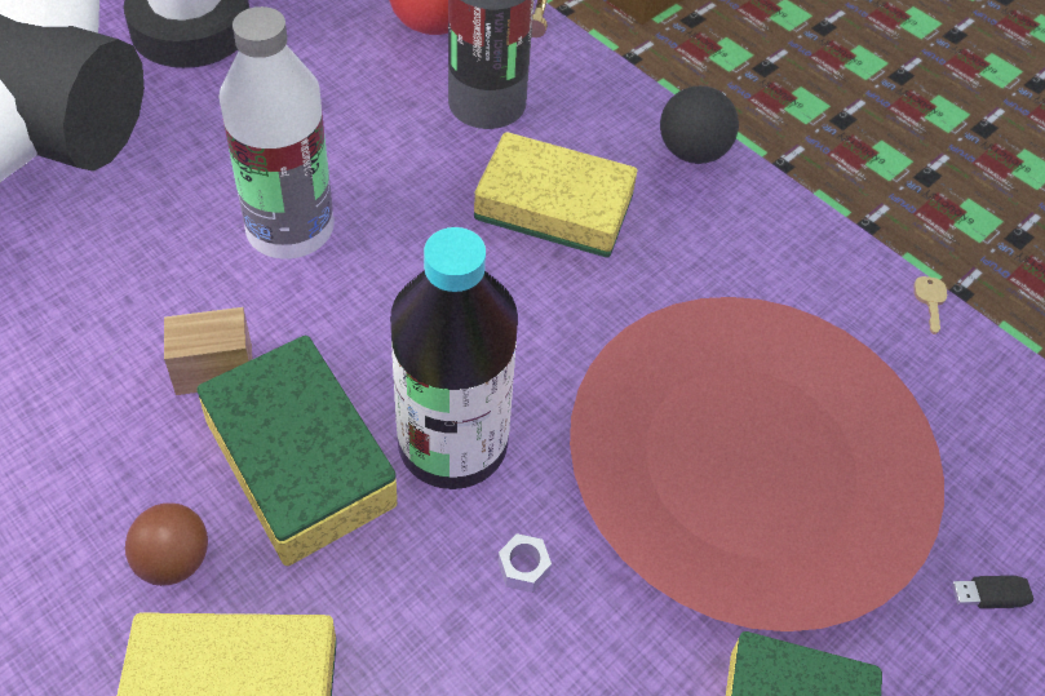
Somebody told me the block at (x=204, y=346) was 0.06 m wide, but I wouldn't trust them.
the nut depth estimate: 0.66 m.
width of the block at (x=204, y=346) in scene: 0.05 m.
